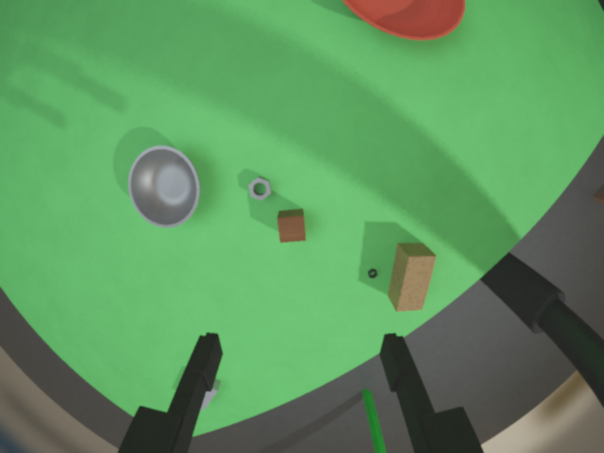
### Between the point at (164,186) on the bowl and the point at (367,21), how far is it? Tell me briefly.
approx 246 millimeters

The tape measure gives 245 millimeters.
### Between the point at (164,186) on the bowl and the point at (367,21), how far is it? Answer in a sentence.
It comes to 245 millimeters.

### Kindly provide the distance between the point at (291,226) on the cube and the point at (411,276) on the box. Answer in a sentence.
I get 130 millimeters.

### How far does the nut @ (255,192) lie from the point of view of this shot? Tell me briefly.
249 millimeters from the camera.

